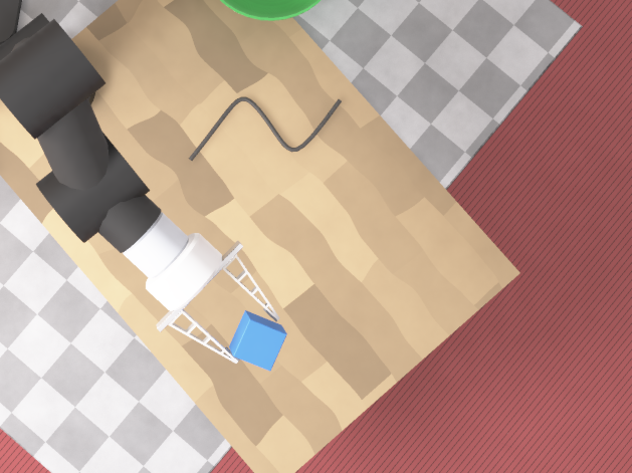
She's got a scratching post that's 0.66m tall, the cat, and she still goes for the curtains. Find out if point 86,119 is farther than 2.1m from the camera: Nope.
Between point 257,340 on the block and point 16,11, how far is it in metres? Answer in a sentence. Point 257,340 on the block and point 16,11 are 0.65m apart.
